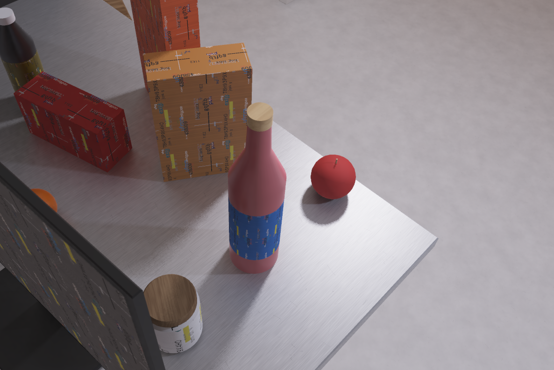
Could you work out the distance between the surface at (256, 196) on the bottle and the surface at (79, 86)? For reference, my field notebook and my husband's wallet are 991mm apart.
563mm
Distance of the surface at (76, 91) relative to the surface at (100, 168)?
134mm
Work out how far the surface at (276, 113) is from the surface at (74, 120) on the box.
1298mm
